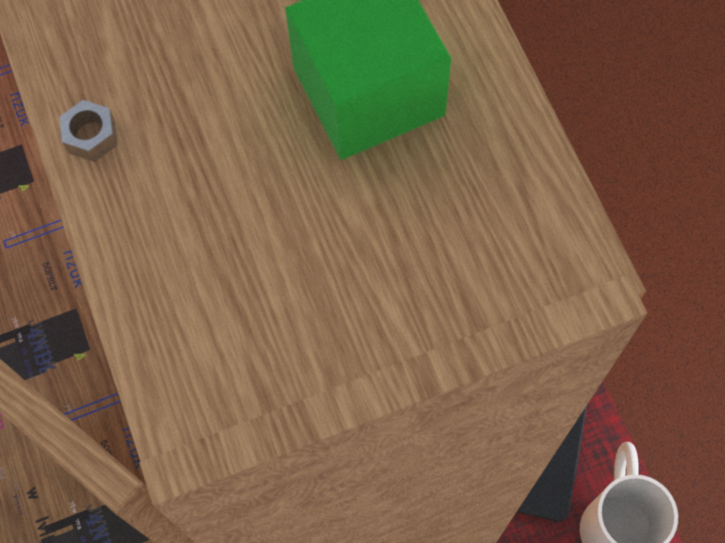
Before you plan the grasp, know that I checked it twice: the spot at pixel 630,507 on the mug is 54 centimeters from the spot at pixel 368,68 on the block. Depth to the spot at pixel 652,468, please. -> ~140 centimeters
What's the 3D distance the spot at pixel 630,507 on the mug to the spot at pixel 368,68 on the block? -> 54 centimeters
